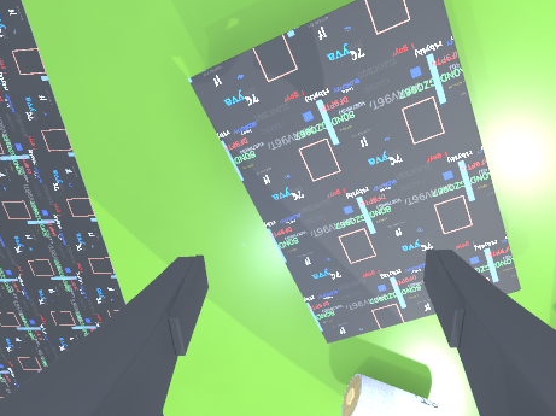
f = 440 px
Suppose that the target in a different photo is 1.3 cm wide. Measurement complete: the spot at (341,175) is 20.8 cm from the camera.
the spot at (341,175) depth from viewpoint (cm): 20.8
